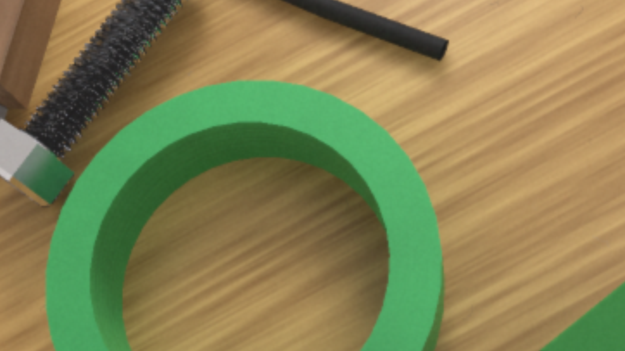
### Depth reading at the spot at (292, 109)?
Depth: 9.6 inches.

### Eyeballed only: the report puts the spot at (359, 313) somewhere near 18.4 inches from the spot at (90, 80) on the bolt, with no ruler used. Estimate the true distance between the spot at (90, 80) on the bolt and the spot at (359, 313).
Roughly 3.9 inches.

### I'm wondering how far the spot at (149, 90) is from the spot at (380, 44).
Approximately 2.8 inches.

